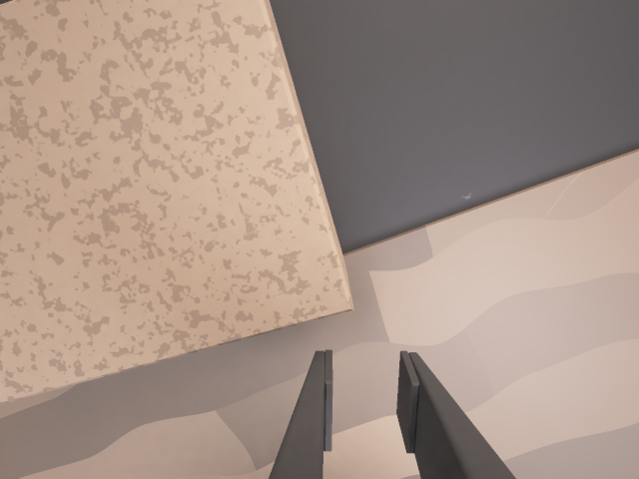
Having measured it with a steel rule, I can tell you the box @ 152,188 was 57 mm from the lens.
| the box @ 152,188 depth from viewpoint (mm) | 57 |
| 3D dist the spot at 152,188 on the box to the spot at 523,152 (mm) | 73 |
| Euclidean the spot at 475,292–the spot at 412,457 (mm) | 47 |
